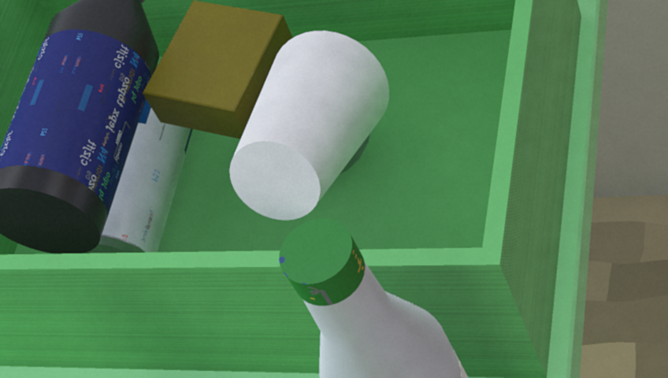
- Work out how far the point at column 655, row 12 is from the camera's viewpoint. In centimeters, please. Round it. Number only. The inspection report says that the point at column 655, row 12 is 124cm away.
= 124
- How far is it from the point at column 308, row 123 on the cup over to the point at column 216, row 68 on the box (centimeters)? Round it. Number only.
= 12
